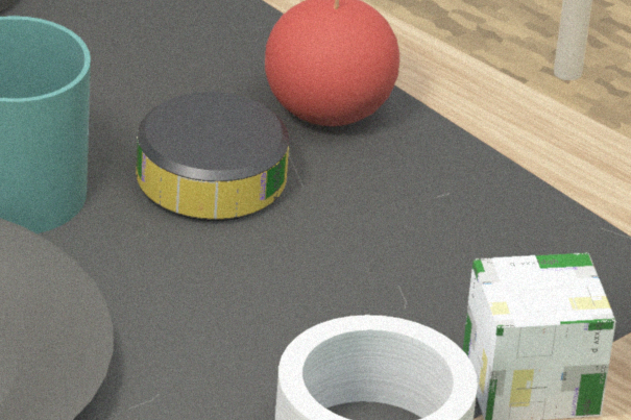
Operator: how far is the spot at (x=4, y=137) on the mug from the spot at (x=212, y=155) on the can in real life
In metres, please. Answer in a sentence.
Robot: A string stretched from the spot at (x=212, y=155) on the can to the spot at (x=4, y=137) on the mug would measure 0.12 m.
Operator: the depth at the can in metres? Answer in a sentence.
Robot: The distance from the camera to the can is 1.85 m.
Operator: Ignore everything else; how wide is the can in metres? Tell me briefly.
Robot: The can measures 0.08 m across.
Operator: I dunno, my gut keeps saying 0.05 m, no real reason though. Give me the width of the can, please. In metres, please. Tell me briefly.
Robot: The can has a width of 0.08 m.
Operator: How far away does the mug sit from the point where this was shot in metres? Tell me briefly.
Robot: Measured from the camera, the mug is 1.81 m away.
